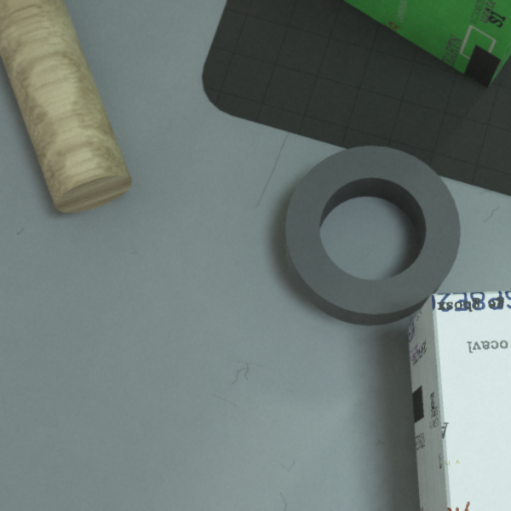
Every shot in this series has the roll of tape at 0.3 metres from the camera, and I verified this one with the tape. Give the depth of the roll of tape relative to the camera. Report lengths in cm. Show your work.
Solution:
Depth = 30.0 cm (your figure)
No estimate is needed, so the answer is 30.0 cm.
